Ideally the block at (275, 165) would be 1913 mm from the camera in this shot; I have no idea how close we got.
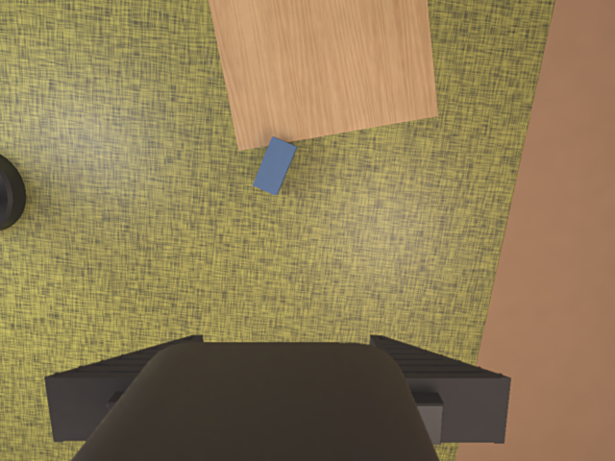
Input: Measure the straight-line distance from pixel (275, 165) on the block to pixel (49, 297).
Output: 300 mm
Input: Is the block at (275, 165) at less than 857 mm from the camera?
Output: Yes
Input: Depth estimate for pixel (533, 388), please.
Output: 1311 mm
